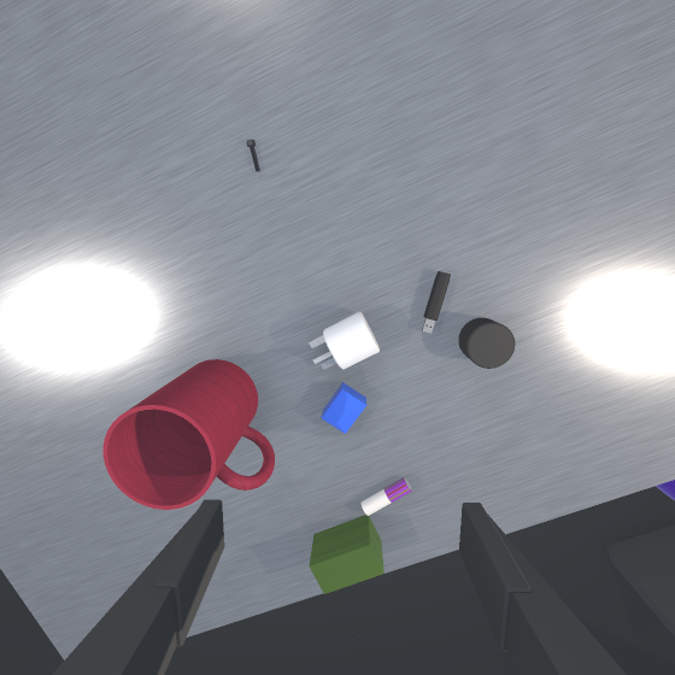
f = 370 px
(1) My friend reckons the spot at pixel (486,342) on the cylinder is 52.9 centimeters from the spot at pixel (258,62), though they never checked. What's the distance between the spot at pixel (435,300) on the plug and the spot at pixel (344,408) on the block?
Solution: About 12.3 centimeters apart.
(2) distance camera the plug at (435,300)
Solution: I'd estimate 31.8 centimeters.
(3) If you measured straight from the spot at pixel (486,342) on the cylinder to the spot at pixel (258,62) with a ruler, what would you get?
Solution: ~29 centimeters
